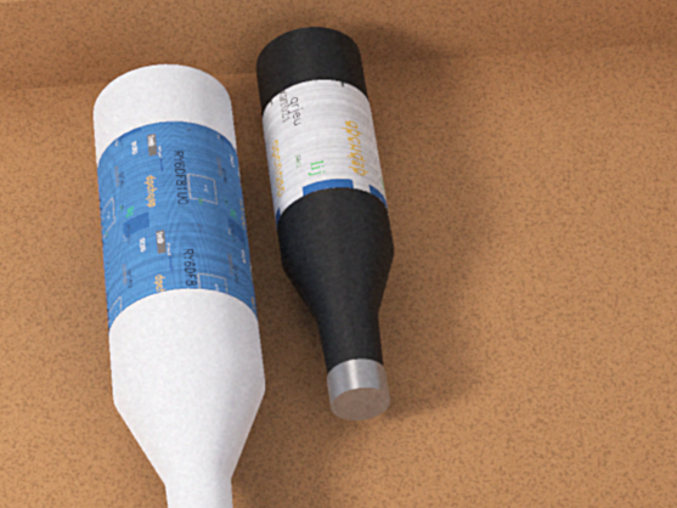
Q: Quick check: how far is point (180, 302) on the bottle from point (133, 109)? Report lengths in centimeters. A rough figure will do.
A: 13 cm
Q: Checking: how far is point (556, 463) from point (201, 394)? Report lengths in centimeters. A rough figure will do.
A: 19 cm
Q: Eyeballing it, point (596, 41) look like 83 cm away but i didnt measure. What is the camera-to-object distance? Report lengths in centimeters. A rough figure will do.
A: 124 cm
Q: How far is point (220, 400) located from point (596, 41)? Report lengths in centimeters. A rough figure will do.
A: 37 cm
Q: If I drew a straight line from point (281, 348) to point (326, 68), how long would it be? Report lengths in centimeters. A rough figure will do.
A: 16 cm
